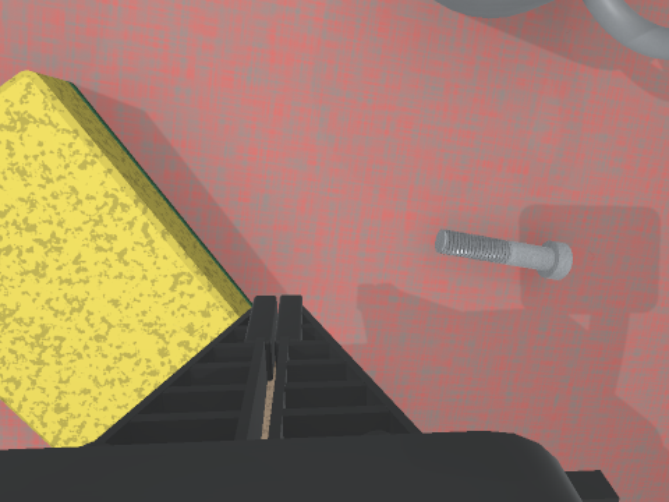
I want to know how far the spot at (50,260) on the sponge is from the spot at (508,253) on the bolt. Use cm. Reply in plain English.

The distance from the spot at (50,260) on the sponge to the spot at (508,253) on the bolt is 16.1 cm.

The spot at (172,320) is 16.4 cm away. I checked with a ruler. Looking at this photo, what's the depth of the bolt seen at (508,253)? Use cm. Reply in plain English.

The z-distance from the camera to the bolt seen at (508,253) is 20.9 cm.

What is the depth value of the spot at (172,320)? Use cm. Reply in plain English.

The depth of the spot at (172,320) is 16.4 cm.

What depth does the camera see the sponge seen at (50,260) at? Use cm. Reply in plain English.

The range from the camera to the sponge seen at (50,260) is 15.4 cm.

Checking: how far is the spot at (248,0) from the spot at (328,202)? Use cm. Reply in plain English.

A string stretched from the spot at (248,0) to the spot at (328,202) would measure 7.6 cm.

